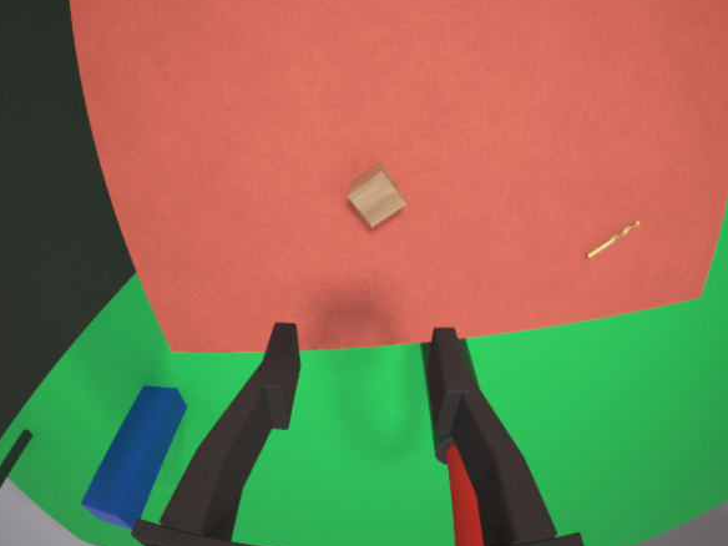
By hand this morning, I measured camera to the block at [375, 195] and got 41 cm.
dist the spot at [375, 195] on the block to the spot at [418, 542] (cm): 361.5
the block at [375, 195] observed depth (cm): 41
